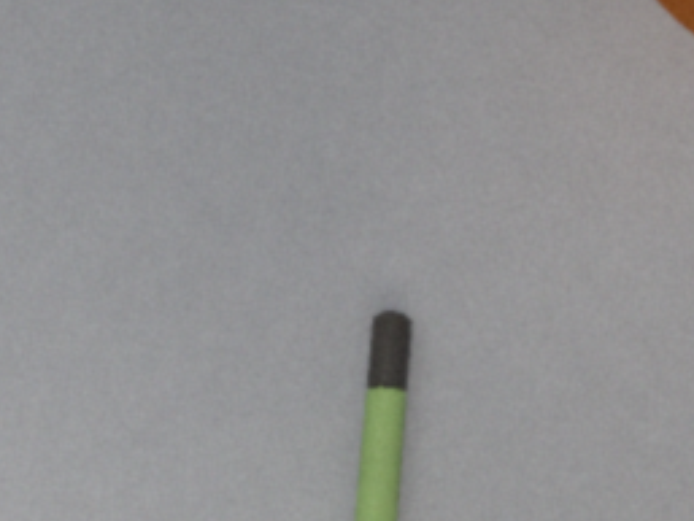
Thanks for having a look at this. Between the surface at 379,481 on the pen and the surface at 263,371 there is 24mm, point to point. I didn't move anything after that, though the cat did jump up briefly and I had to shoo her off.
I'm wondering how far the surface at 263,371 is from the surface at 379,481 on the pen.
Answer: 24mm
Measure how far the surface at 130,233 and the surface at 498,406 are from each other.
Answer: 60mm
